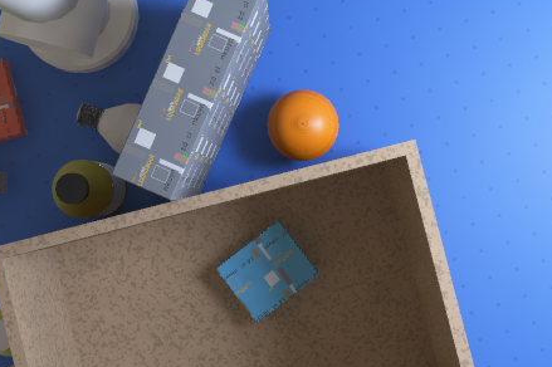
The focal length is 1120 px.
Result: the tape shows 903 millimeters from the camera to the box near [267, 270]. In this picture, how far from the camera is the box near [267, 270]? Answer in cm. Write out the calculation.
Distance from the camera = 90.3 cm, as given
Answer: 90.3 cm
